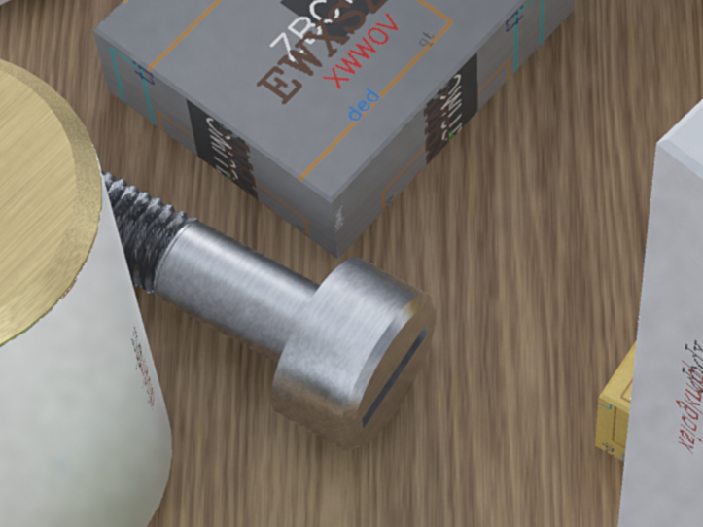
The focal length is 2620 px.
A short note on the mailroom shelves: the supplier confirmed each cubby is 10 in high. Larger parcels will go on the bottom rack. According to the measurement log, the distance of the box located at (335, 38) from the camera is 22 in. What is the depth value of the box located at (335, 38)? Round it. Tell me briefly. You said it's 22 in.
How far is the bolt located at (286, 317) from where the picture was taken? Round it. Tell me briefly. That's 21 in.
